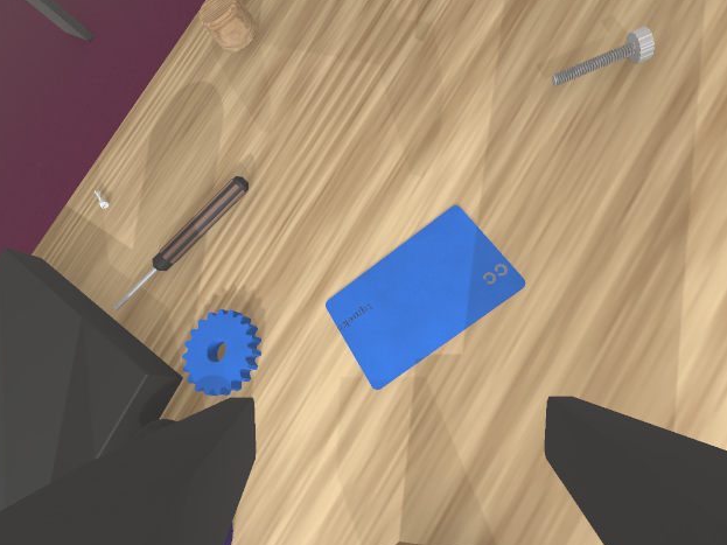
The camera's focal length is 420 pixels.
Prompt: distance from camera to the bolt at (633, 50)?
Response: It's about 19 cm away.

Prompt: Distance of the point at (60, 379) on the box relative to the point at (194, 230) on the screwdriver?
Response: The distance is about 11 cm.

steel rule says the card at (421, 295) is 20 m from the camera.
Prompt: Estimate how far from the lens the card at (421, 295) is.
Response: It looks closer to 20 cm, so I'd double-check that 20 m.

